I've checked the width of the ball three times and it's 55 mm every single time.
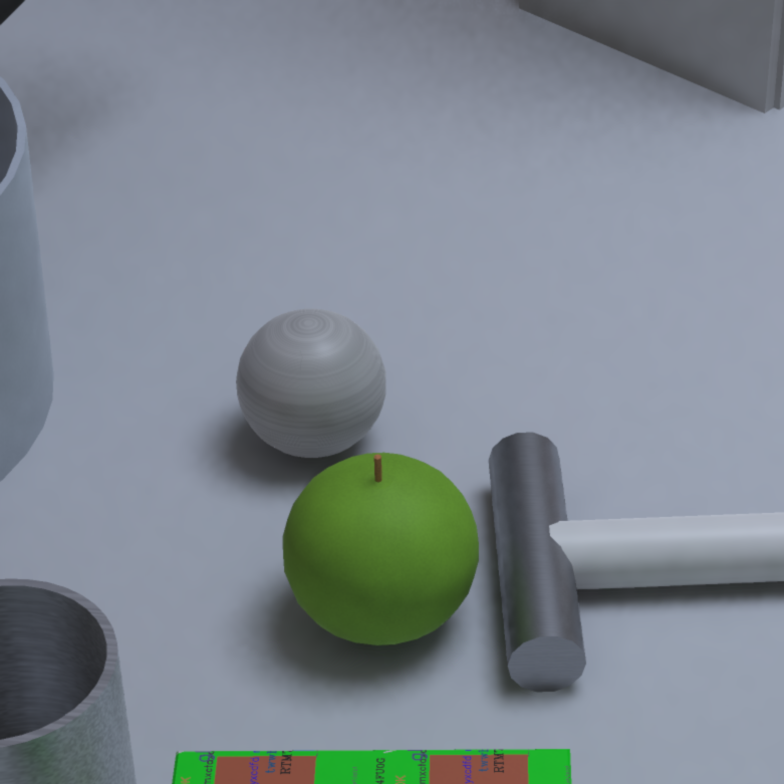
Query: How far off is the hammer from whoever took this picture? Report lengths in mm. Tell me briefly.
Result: Depth: 837 mm.
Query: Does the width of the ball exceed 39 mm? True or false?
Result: true
